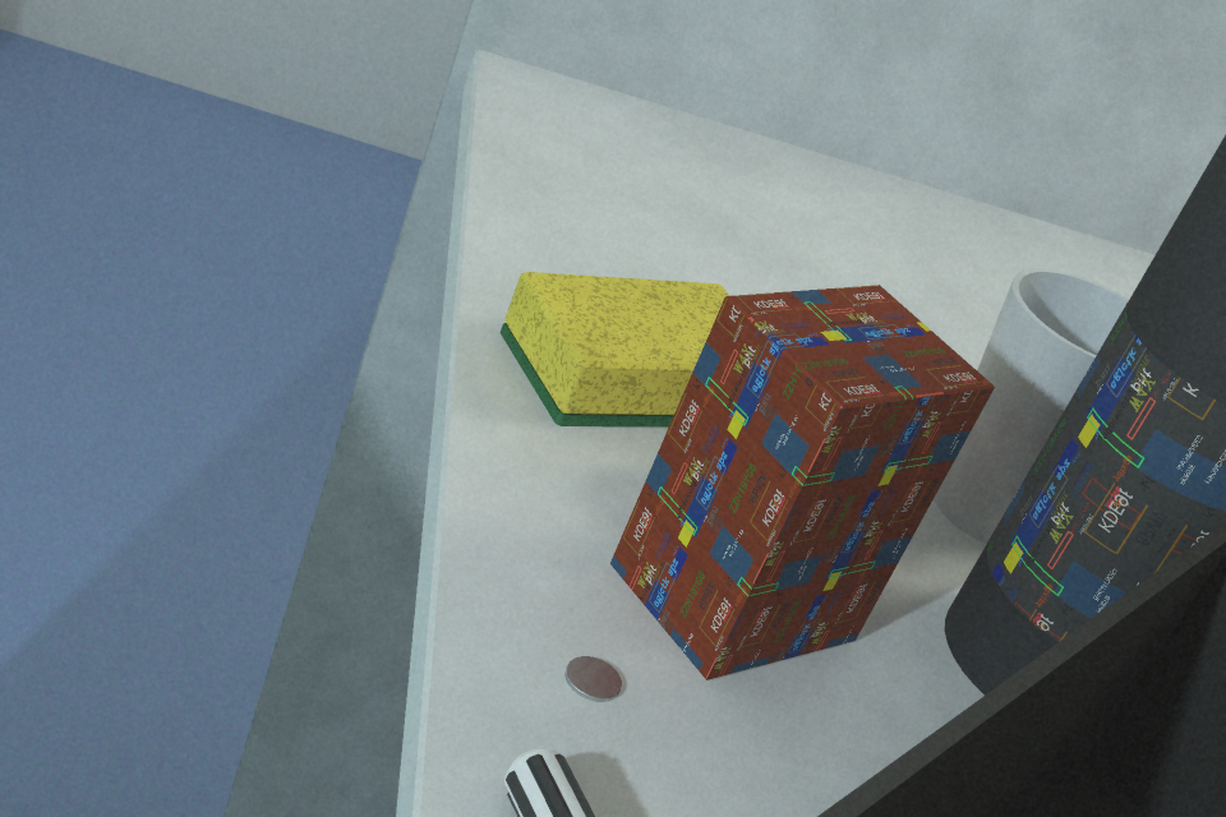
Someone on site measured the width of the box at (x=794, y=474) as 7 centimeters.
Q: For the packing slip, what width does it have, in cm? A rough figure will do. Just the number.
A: 7
